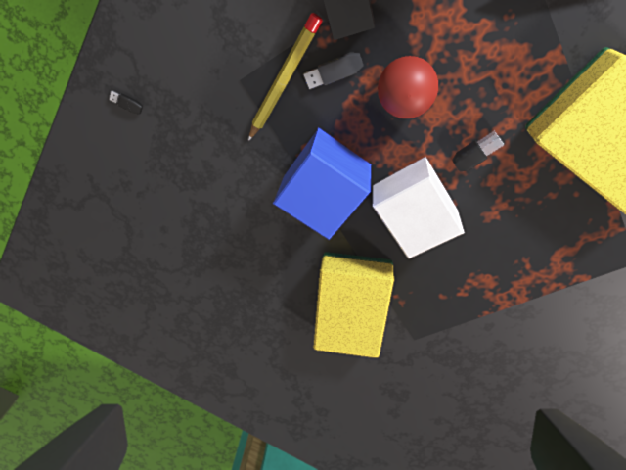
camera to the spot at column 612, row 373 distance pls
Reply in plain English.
The camera is 48.4 centimeters from the spot at column 612, row 373.
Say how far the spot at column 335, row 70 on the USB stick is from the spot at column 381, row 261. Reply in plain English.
Looks like 17.9 centimeters.
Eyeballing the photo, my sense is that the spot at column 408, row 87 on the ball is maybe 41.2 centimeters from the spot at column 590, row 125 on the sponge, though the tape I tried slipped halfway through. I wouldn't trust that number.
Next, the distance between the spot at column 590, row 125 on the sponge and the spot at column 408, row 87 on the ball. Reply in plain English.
Roughly 13 centimeters in a straight line.
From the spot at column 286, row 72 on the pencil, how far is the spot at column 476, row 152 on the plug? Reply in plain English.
Approximately 15.9 centimeters.
